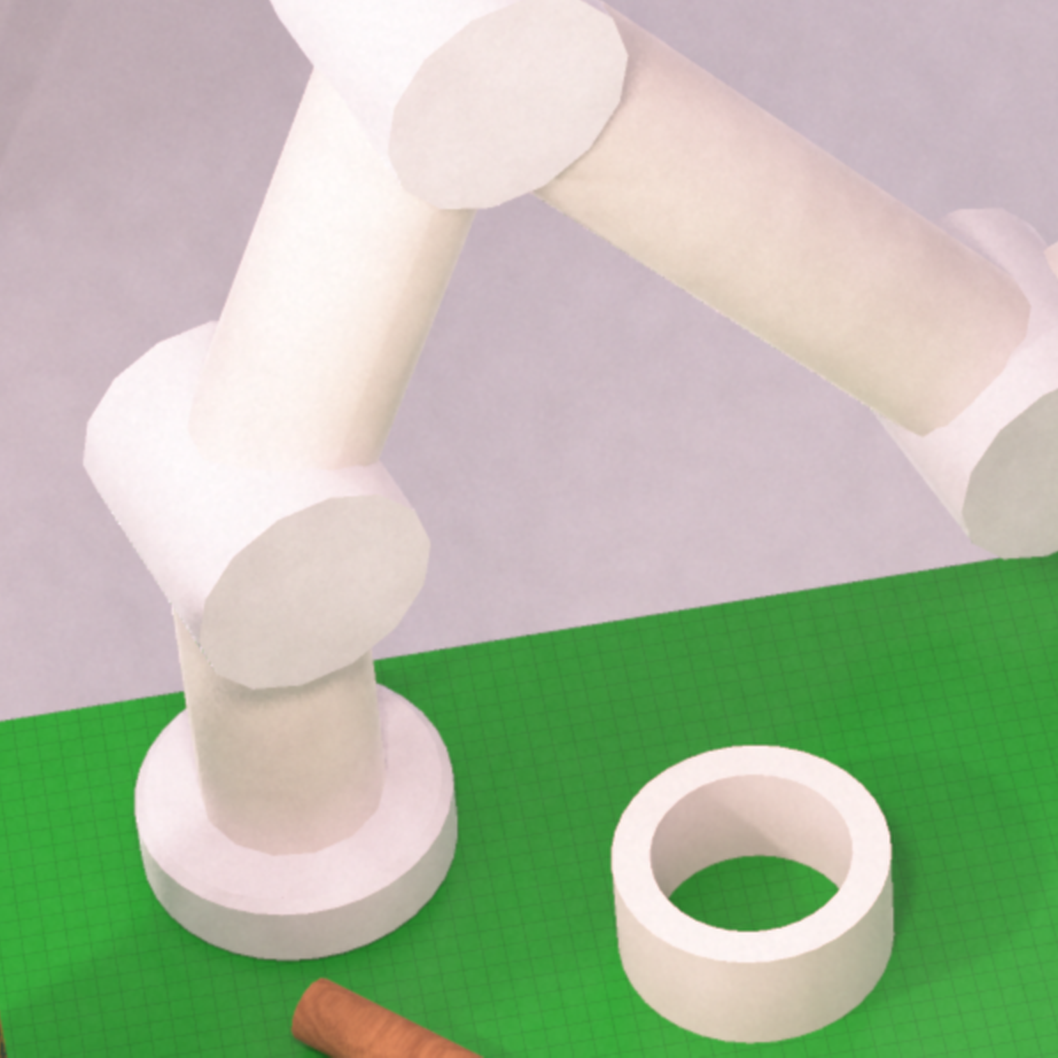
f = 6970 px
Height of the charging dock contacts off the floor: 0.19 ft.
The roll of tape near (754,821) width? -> 0.3 ft.
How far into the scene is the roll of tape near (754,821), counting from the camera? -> 8.7 ft.
